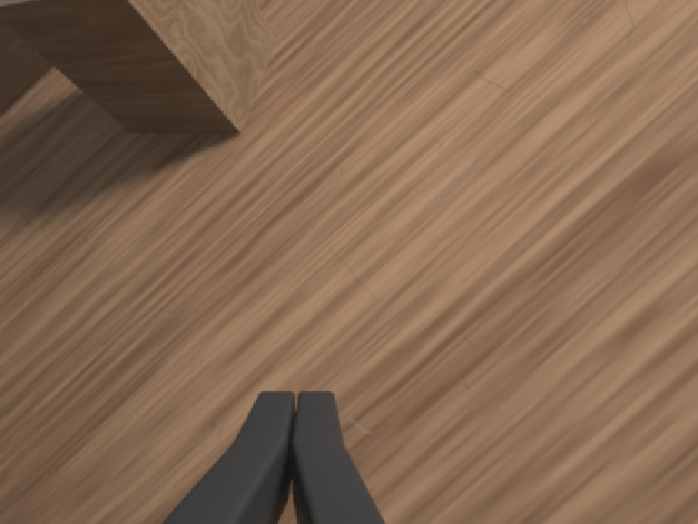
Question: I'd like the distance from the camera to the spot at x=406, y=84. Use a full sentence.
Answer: The distance between the lens and the spot at x=406, y=84 is 19.3 centimeters.

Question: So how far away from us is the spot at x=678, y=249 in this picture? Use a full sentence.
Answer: Along the camera's viewing axis, the spot at x=678, y=249 is 13.7 centimeters out.

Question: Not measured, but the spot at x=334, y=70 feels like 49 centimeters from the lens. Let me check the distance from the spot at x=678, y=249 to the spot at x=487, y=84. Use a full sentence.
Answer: In the real scene, the spot at x=678, y=249 and the spot at x=487, y=84 are separated by 8.3 centimeters, point to point.

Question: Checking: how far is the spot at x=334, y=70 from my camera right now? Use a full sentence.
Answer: The camera sees the spot at x=334, y=70 at a depth of 20.9 centimeters.

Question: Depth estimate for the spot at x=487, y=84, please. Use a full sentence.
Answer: The spot at x=487, y=84 has a depth from the camera of 18 centimeters.

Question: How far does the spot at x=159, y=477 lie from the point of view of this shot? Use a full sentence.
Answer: The distance between the lens and the spot at x=159, y=477 is 16.1 centimeters.

